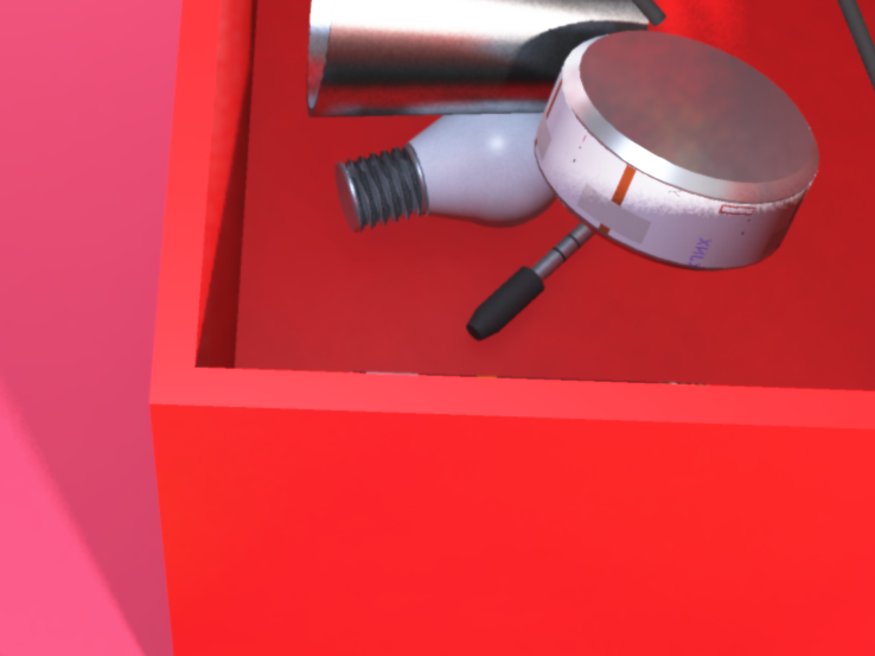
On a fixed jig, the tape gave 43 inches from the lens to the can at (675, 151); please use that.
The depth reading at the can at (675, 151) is 43 inches.
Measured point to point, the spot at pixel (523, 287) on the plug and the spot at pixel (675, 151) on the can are 6.8 inches apart.
